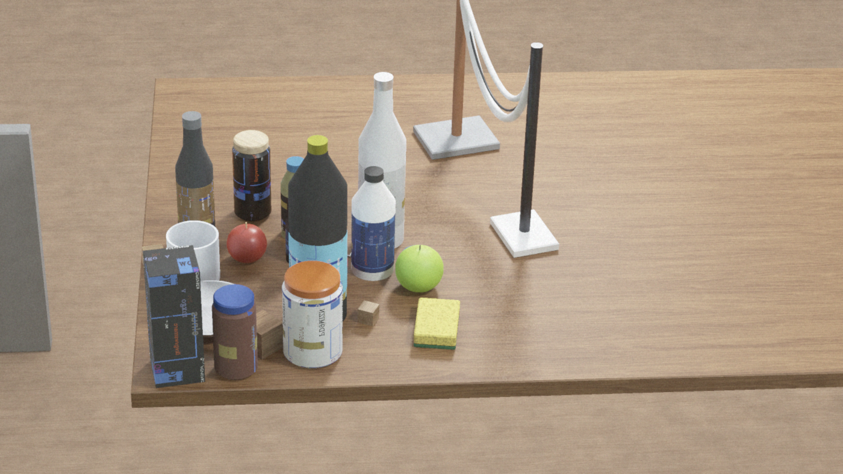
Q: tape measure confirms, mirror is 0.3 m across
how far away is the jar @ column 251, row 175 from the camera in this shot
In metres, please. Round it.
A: 3.1
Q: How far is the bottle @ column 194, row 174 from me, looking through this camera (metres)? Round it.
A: 3
